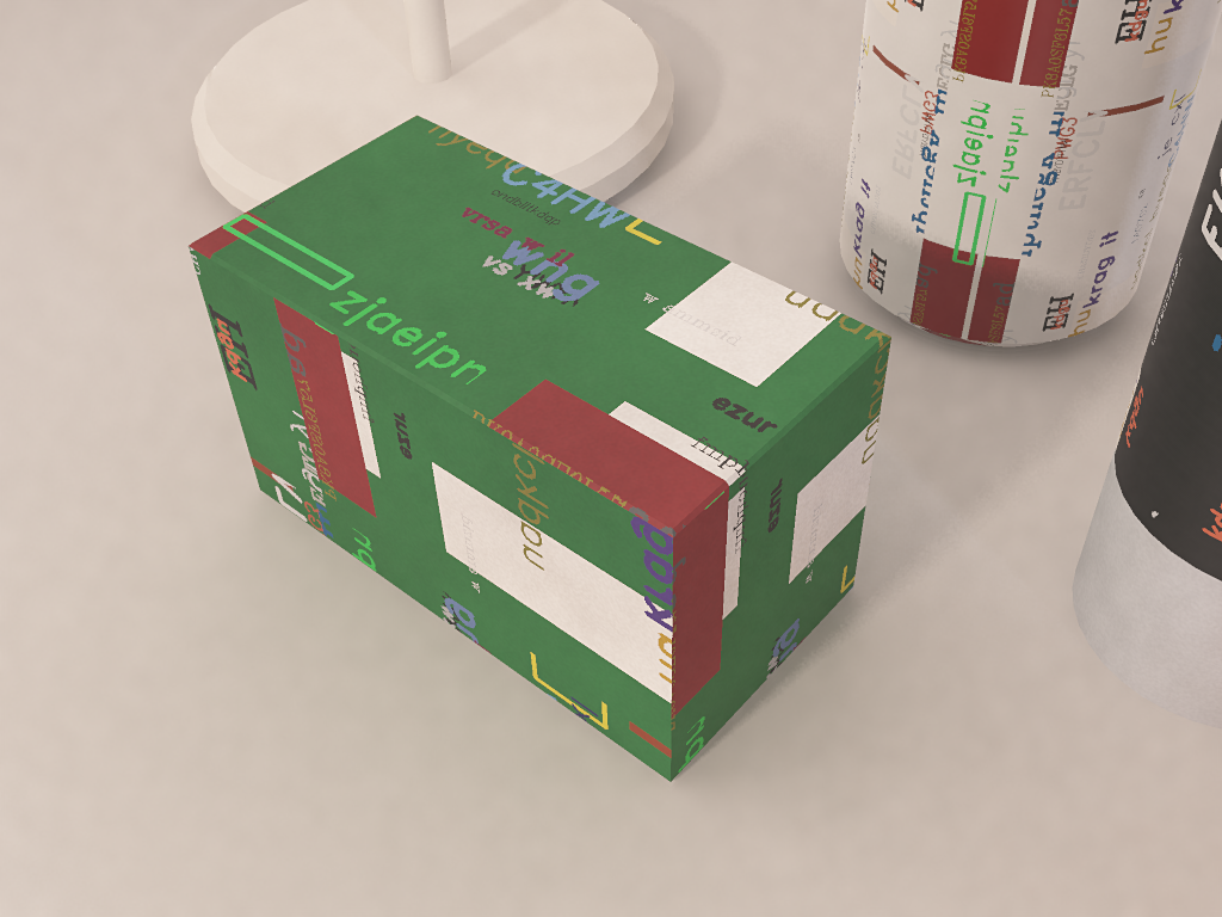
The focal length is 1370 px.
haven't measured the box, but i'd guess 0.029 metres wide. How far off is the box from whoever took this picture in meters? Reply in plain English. Approximately 0.235 metres.
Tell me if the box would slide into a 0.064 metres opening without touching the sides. No.
